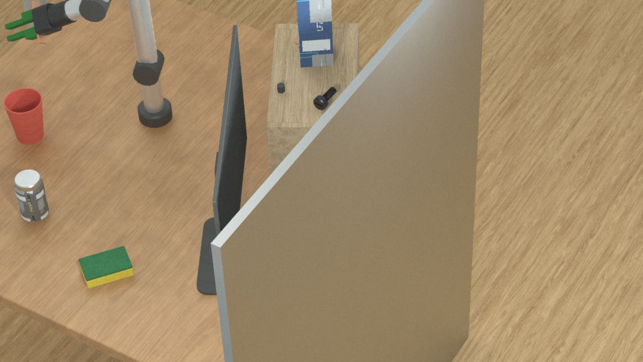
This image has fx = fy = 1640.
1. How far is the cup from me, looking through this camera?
368 centimeters
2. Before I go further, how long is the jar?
12 centimeters
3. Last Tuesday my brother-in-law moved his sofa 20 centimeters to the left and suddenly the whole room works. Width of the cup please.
8 centimeters
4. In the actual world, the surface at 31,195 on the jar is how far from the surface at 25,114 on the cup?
24 centimeters
